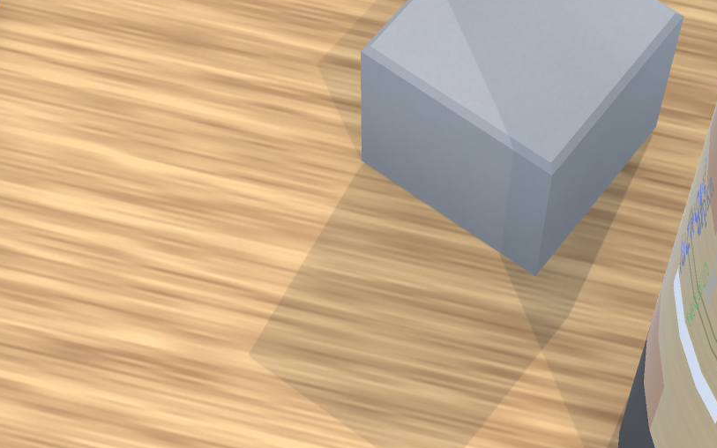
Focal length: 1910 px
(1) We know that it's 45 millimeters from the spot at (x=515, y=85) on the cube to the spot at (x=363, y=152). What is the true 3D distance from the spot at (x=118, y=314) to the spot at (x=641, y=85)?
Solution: Straight line: 104 millimeters.
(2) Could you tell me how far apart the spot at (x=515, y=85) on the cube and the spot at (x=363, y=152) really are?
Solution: Based on your figure, 45 millimeters.
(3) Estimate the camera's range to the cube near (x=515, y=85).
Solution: 326 millimeters.
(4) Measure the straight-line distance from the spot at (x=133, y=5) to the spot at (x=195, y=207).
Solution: 48 millimeters
